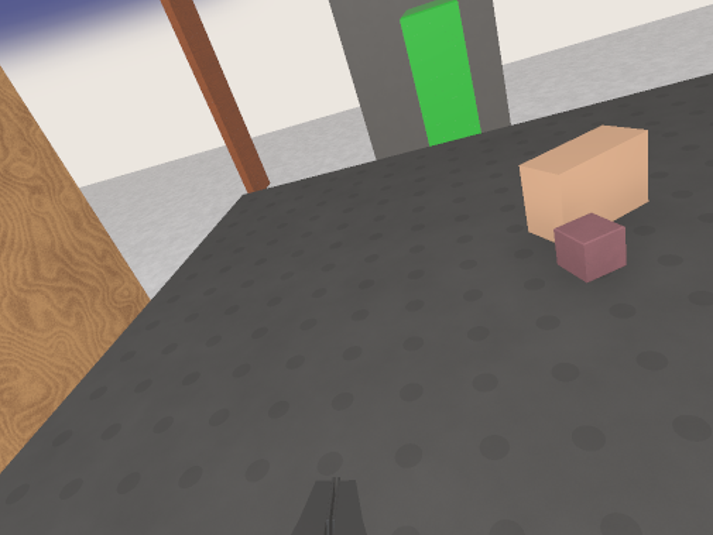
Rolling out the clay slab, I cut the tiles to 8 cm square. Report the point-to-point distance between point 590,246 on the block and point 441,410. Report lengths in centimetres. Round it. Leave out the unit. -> 15
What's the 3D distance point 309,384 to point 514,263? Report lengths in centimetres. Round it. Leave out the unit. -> 19
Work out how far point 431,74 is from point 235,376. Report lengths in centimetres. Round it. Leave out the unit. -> 116
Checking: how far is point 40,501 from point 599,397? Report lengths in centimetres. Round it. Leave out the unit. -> 35
